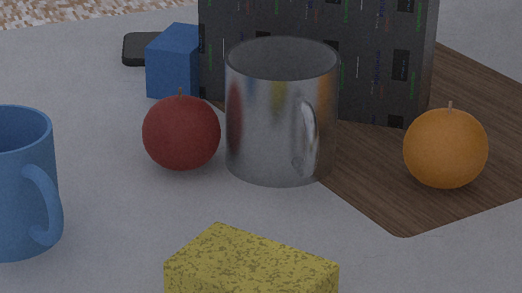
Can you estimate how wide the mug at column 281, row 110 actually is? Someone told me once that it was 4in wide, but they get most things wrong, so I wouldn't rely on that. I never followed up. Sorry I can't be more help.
3.4in
